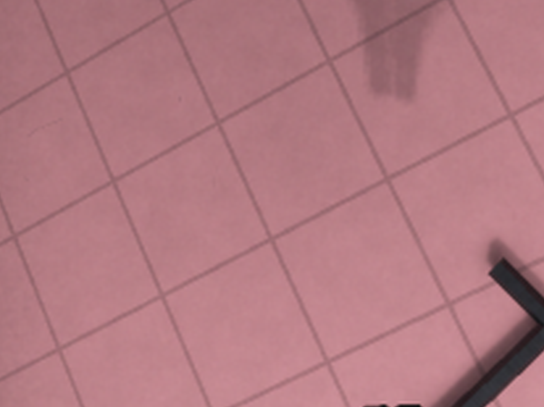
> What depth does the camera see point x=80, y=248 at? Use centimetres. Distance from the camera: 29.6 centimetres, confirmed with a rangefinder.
29.6 centimetres
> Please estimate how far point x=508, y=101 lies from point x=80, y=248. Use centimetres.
16.8 centimetres
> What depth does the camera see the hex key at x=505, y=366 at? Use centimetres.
23.2 centimetres
